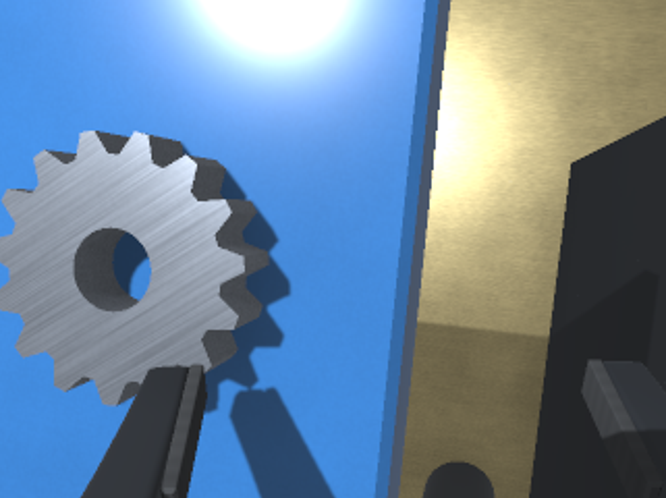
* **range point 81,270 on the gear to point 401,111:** 0.06 metres
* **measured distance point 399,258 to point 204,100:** 0.04 metres
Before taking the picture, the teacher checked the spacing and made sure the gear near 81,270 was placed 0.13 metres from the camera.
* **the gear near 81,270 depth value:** 0.13 metres
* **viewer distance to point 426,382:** 1.01 metres
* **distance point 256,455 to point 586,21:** 0.93 metres
